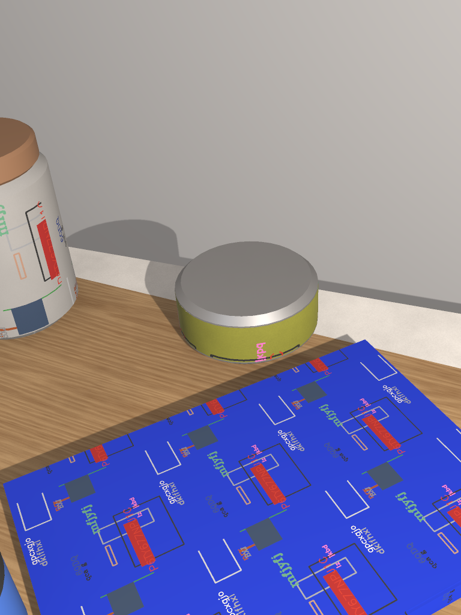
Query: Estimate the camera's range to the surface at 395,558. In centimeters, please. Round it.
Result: About 28cm
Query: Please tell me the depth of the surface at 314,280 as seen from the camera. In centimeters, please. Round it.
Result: About 40cm
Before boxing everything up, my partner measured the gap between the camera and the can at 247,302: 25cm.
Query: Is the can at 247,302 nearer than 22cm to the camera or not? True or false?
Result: False
